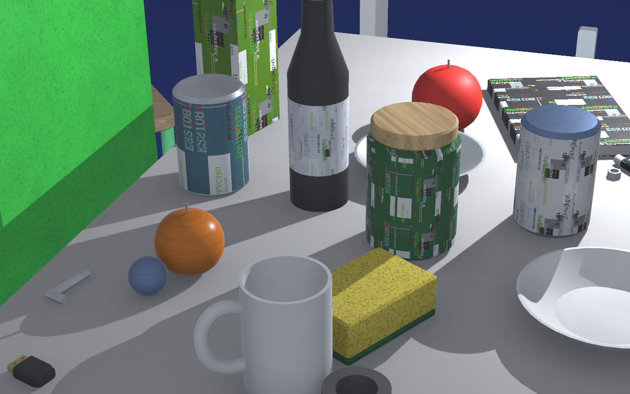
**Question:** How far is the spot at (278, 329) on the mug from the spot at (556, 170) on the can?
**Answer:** approximately 349 mm

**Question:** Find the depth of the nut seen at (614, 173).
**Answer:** approximately 1126 mm

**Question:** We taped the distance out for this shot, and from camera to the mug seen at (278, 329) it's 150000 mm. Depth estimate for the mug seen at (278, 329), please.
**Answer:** That 150000 mm doesn't fit this picture. I'd estimate 772 mm.

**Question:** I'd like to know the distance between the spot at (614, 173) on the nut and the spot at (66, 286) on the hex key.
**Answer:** approximately 573 mm

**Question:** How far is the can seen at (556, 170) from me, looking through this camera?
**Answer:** approximately 985 mm

